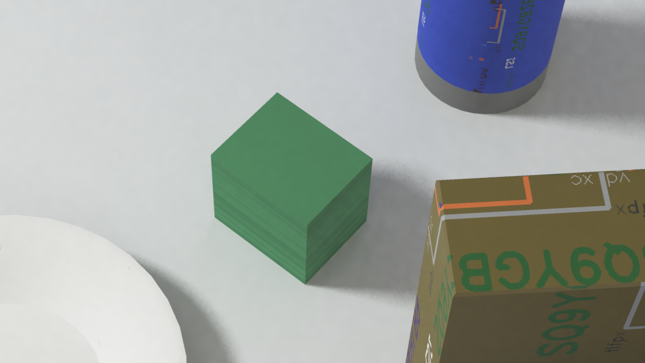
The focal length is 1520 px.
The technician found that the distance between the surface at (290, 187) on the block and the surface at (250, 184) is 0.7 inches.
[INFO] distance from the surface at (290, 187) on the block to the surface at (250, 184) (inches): 0.7
